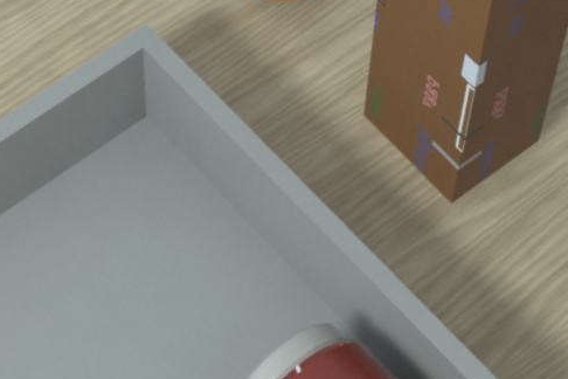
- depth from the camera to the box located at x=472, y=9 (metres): 1.043
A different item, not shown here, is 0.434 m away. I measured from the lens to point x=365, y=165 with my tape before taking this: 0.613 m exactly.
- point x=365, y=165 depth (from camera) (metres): 0.613
